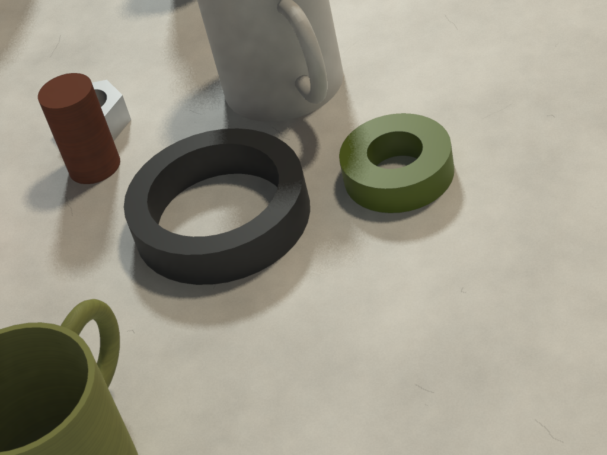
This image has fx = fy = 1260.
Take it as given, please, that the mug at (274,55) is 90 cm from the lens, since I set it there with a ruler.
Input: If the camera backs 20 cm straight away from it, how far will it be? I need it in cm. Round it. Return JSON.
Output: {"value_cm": 110}
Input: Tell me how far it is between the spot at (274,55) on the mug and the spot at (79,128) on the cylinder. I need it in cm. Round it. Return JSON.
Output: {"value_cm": 15}
